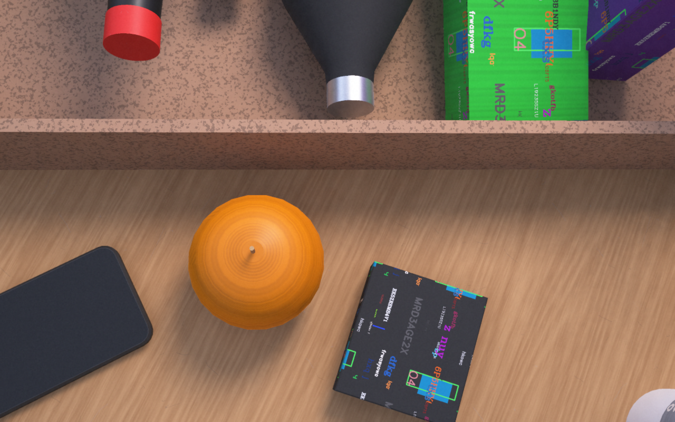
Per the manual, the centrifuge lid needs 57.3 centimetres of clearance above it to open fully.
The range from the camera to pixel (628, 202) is 46.6 centimetres.
